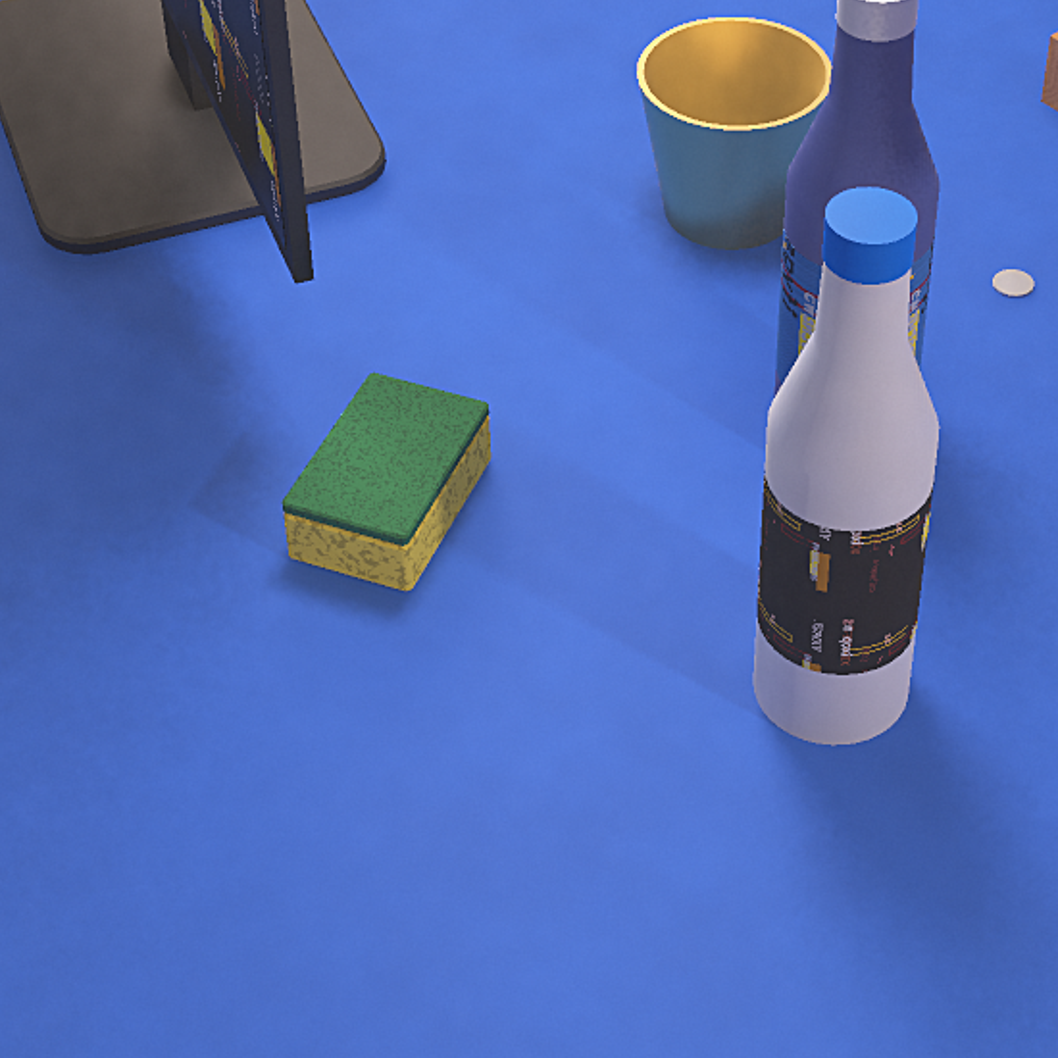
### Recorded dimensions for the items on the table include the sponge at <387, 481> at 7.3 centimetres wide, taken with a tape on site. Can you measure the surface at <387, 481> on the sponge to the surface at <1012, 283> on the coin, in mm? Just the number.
375

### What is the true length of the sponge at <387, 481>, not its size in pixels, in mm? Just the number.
104

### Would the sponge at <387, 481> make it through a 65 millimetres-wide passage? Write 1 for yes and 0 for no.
0

